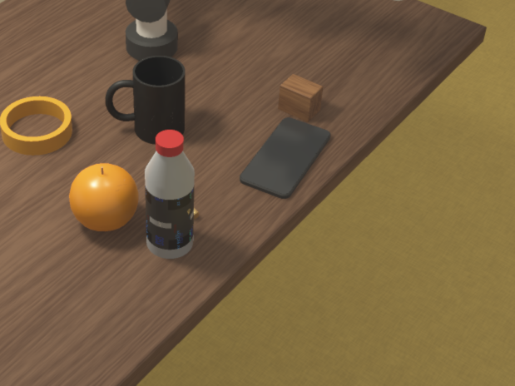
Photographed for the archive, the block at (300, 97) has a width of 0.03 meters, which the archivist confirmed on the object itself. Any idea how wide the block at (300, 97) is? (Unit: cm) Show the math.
Actual size ≈ 3.0 cm (your figure)
Answer: 3.0 cm
